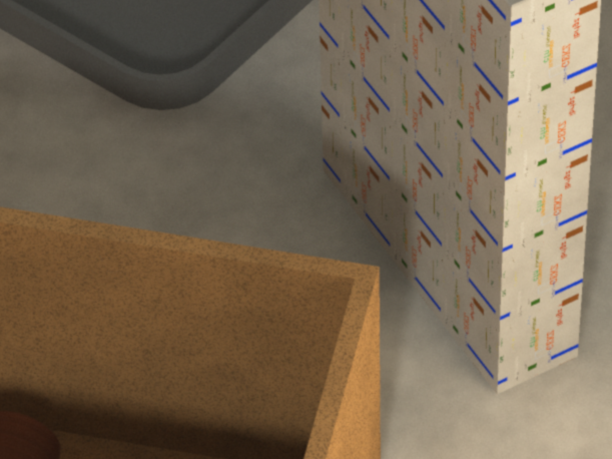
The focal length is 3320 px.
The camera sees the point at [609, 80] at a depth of 196 cm.
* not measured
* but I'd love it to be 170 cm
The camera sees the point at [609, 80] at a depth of 196 cm.
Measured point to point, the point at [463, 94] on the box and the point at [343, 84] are 16 cm apart.
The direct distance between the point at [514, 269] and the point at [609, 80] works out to 26 cm.
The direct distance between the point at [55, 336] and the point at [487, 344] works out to 24 cm.
